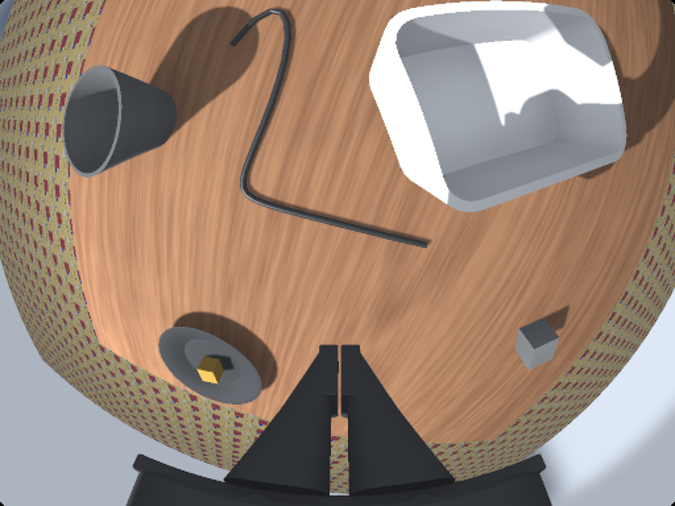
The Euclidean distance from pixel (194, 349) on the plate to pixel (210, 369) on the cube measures 4cm.
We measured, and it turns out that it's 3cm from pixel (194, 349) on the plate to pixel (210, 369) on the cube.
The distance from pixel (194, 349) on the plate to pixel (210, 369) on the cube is 3cm.
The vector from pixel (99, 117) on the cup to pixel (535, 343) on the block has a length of 40cm.
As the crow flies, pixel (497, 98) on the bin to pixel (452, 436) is 43cm.
